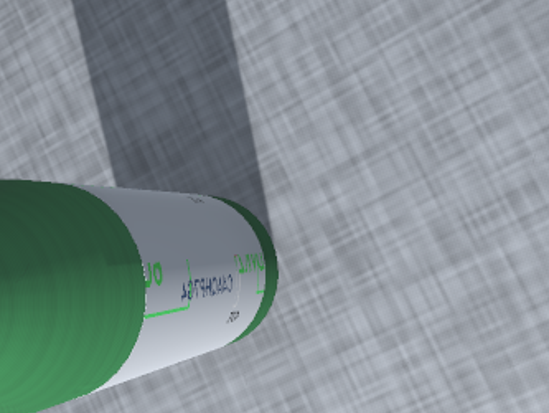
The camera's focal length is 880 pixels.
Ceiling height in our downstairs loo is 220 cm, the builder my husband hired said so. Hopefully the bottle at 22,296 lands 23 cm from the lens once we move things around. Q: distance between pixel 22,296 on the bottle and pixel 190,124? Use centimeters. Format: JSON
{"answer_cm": 16}
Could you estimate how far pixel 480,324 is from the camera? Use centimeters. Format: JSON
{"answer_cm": 30.2}
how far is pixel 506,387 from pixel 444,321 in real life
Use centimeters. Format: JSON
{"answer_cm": 3}
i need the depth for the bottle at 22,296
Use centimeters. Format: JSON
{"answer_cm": 18.7}
